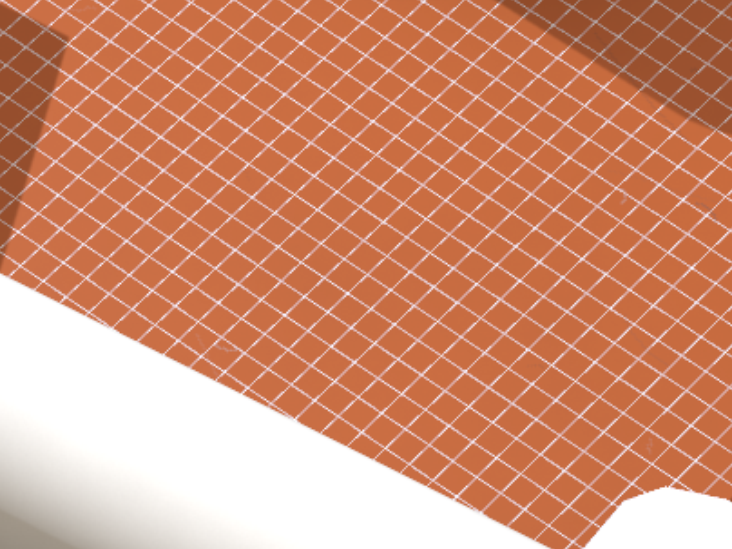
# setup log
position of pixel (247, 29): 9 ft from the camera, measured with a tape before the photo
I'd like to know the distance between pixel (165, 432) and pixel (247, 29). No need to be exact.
2 ft
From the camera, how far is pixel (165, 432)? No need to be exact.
7 ft
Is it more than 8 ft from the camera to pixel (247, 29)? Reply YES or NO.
YES
